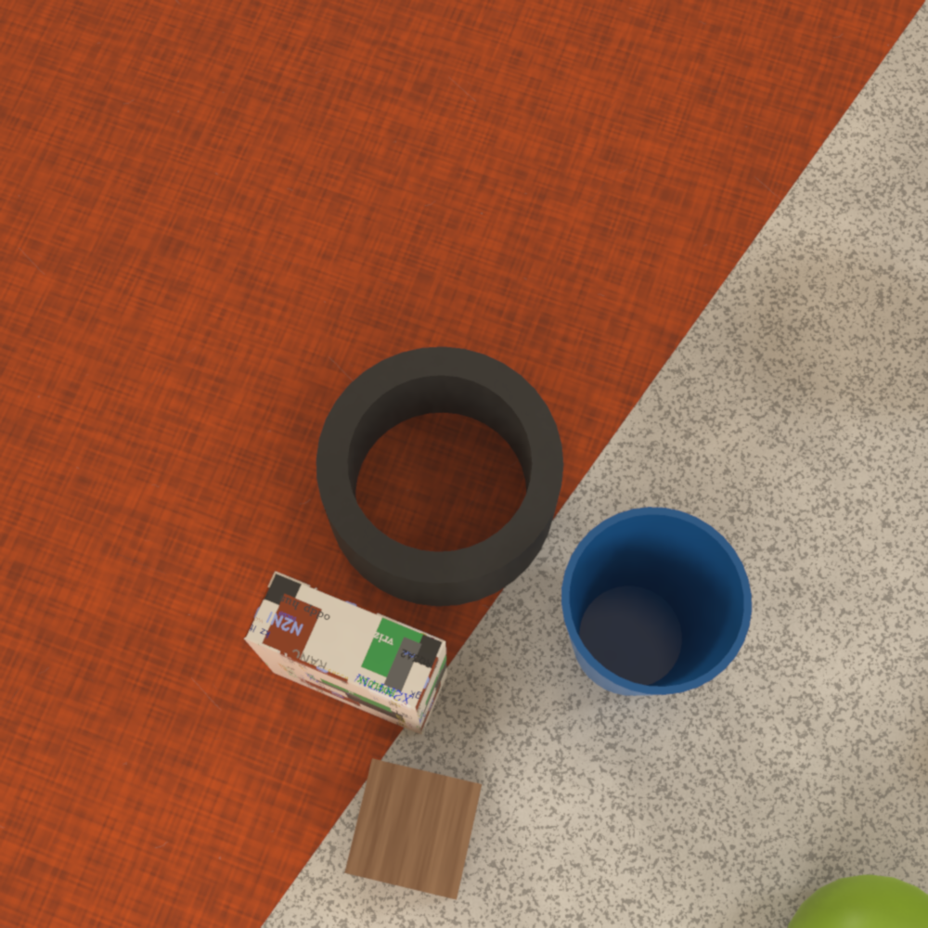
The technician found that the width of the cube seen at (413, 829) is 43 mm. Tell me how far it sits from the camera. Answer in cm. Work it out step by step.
Physical size = 4.3 cm, as given
Opposite edges: (359, 815), (469, 842)
Apparent size = √((469 − 359)² + (842 − 815)²) = 113 px
Focal length ≈ 1380 px
Depth = focal length × physical size ÷ apparent size = 1380 × 4.3 ÷ 113 = 52.5 cm
